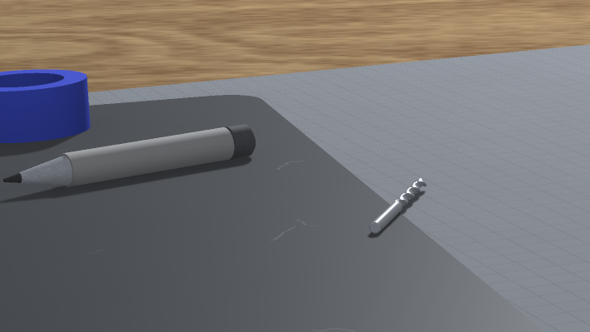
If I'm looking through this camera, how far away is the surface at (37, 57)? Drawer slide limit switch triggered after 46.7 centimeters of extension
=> 403.5 centimeters
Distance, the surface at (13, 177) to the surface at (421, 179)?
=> 13 centimeters
